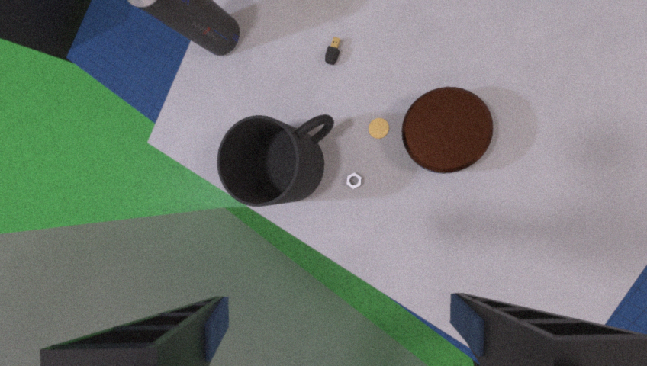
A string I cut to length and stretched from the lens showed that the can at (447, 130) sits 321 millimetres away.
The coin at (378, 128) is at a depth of 374 millimetres.
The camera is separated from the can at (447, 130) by 321 millimetres.
